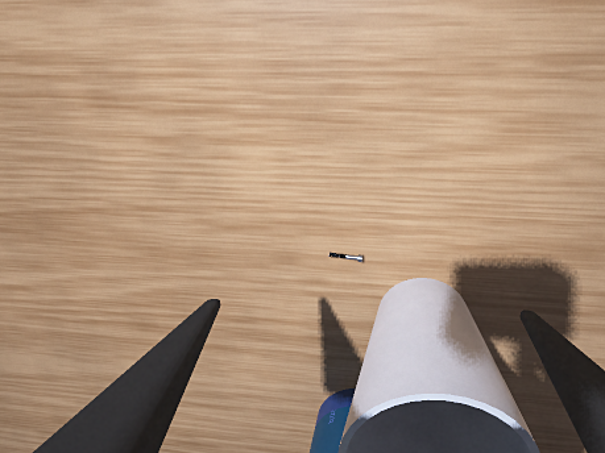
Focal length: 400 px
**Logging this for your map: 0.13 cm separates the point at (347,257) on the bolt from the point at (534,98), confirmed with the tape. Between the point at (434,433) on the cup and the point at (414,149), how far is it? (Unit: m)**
Around 0.148 m

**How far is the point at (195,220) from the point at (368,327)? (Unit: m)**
Around 0.127 m

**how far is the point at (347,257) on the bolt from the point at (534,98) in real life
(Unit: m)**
Roughly 0.132 m. The 0.13 cm figure must have the wrong number or unit.

